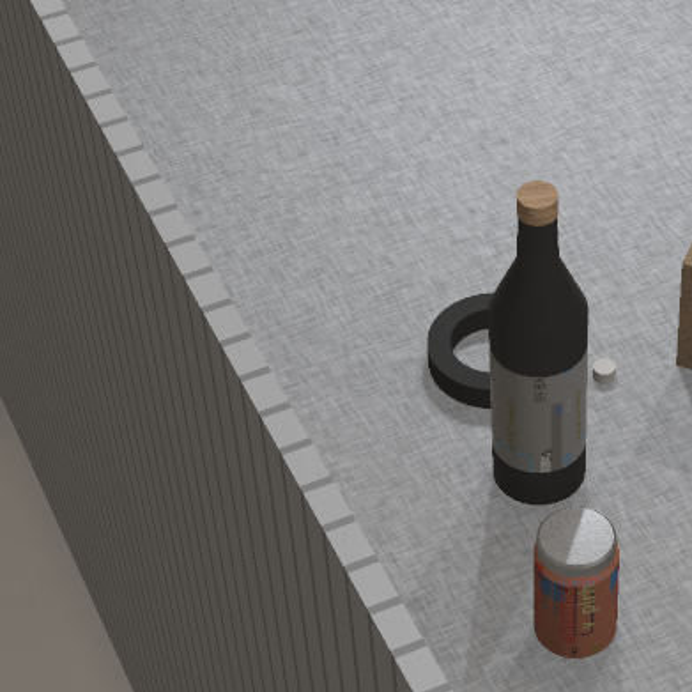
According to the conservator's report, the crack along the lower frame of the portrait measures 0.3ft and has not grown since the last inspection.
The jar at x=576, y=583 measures 0.2ft across.
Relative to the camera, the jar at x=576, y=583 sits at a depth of 5.3ft.
